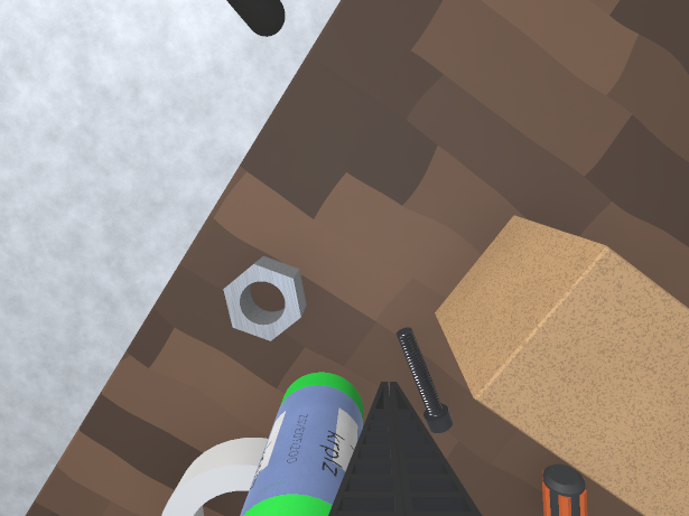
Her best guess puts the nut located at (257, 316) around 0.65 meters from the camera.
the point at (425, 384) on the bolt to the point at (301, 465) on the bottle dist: 0.09 meters.
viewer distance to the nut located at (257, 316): 0.23 meters.
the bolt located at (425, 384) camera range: 0.23 meters.
